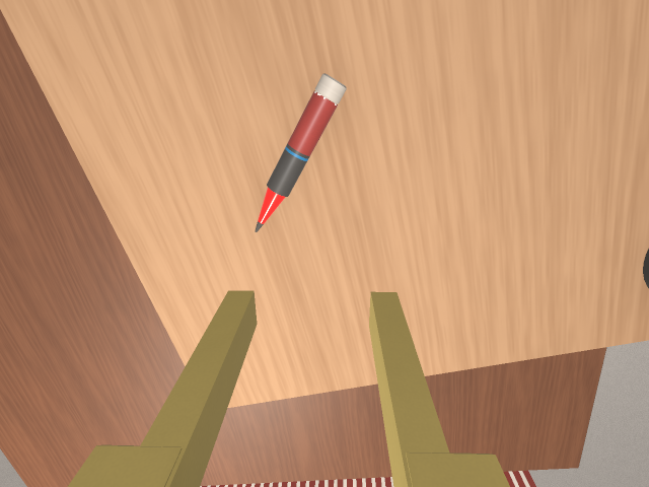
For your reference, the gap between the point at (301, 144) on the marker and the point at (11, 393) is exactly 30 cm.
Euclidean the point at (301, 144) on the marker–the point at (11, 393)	30 cm
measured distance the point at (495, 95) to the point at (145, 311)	24.6 cm
